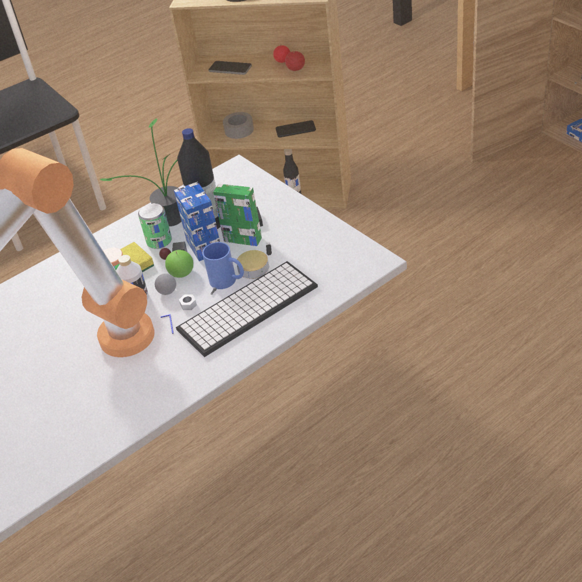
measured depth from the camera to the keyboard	224 cm.
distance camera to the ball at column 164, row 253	242 cm.
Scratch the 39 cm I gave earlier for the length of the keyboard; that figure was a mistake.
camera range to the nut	227 cm.
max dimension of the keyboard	36 cm.
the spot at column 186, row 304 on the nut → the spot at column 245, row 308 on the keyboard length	16 cm.
